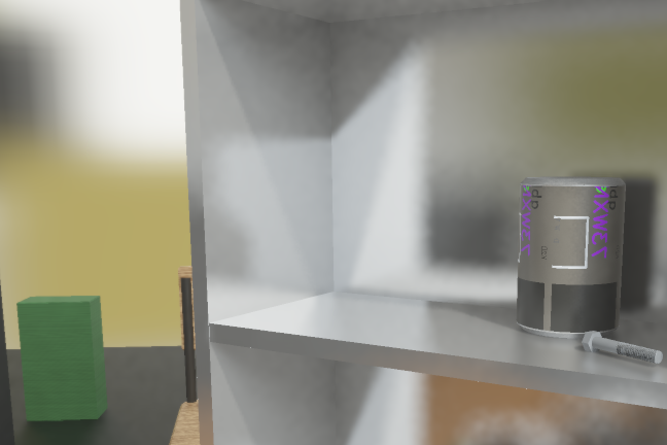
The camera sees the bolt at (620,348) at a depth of 500 mm.
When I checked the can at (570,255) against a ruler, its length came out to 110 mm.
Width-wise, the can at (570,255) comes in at 72 mm.
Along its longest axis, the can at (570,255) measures 110 mm.
